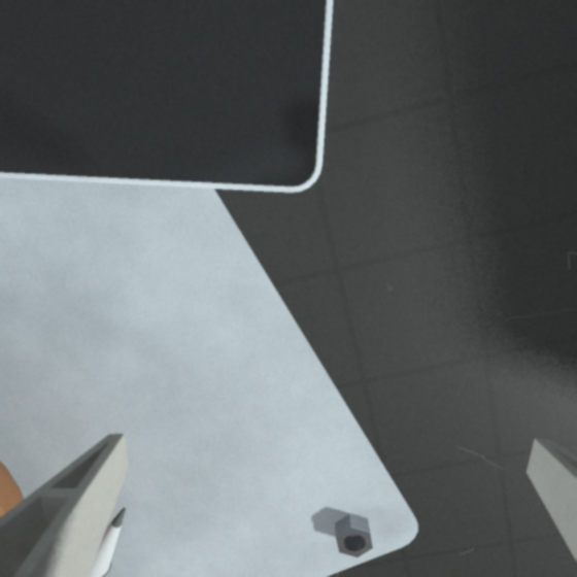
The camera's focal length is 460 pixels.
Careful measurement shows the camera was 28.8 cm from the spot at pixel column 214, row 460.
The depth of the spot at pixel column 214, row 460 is 28.8 cm.
